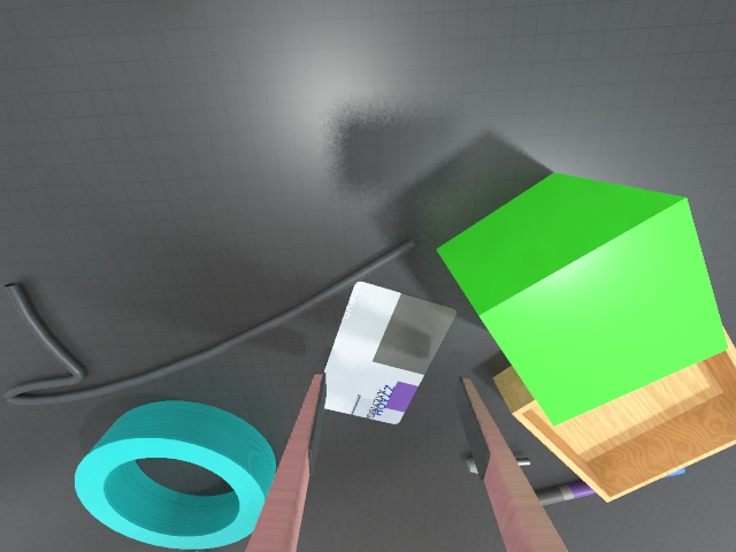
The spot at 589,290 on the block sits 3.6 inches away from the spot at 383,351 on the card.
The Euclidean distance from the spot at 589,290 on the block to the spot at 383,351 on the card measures 3.6 inches.
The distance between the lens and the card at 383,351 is 5.8 inches.
